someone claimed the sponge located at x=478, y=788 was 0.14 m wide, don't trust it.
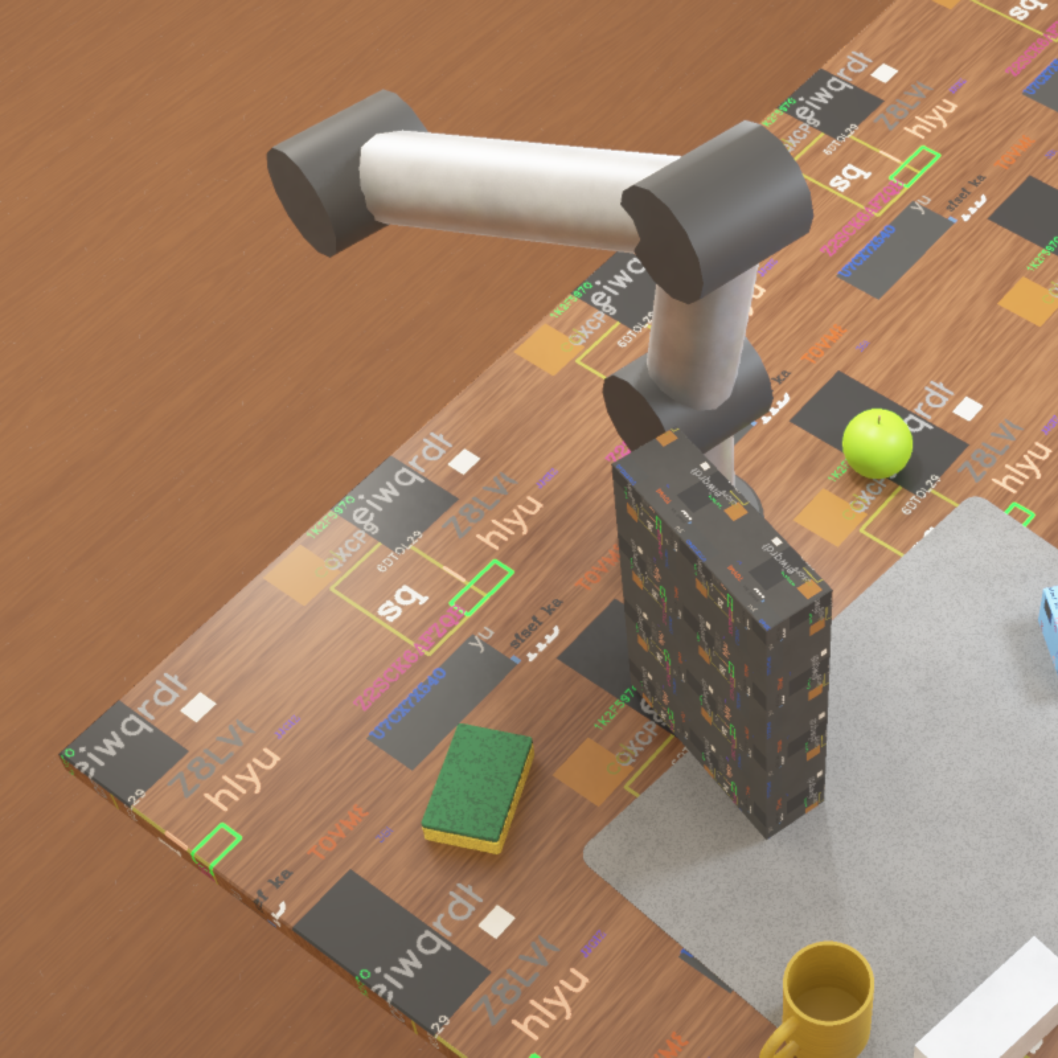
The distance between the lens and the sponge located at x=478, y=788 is 1.78 m.
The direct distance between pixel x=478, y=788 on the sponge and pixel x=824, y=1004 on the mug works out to 0.33 m.
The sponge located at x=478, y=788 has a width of 0.07 m.
